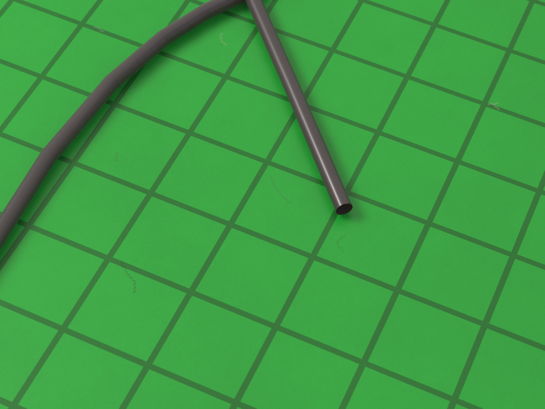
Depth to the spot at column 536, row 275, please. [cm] Estimated at 37.8 centimeters.
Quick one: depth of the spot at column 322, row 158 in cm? Somewhere near 39.4 centimeters.
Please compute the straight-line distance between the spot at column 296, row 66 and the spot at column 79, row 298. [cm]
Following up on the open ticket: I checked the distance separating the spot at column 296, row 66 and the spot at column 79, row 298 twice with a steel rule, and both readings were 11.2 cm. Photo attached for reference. I get 11.2 centimeters.
